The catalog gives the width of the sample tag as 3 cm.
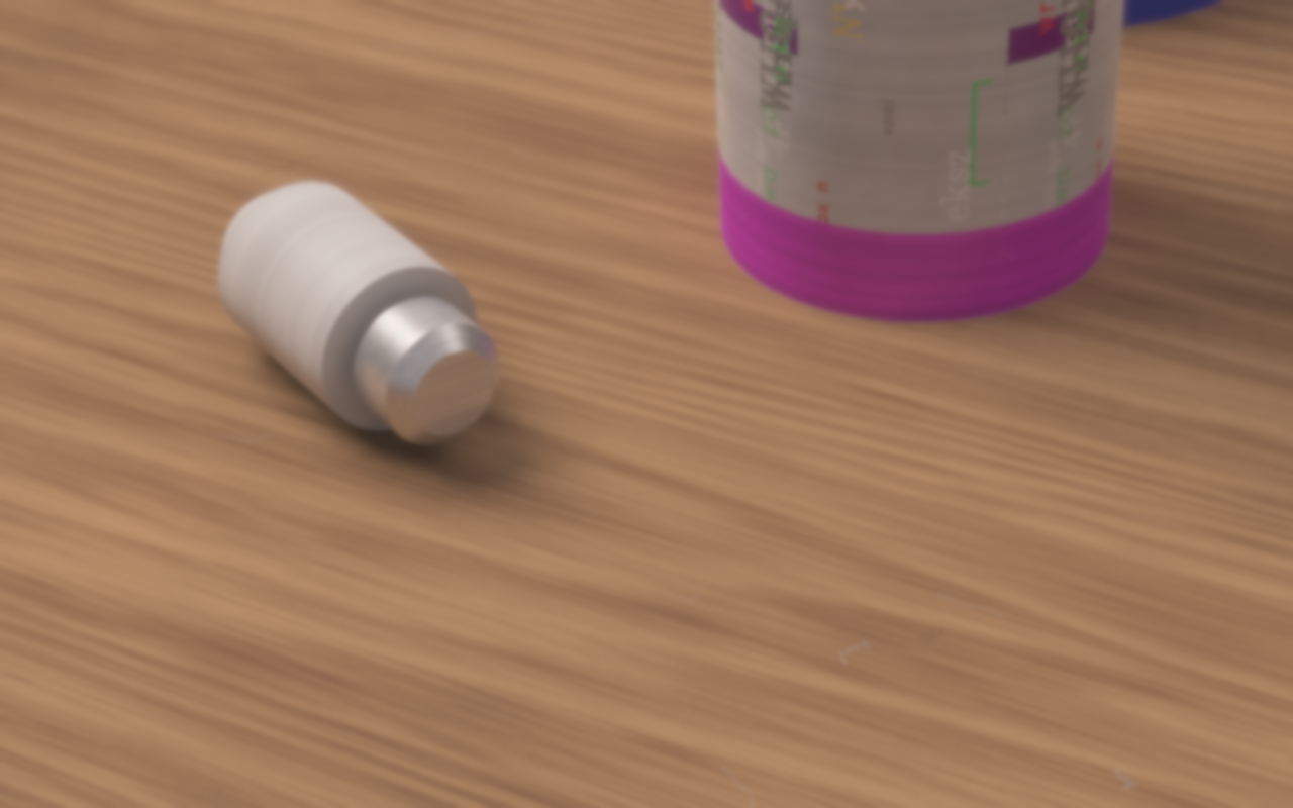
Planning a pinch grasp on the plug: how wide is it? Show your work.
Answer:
Depth ≈ 39.6 cm
Endpoints: (303, 382), (416, 246)
Size in the image = √((416 − 303)² + (382 − 246)²) = 177 px
Focal length ≈ 2900 px
True size = depth × size in the image ÷ focal length = 39.6 × 177 ÷ 2900 = 2.4 cm
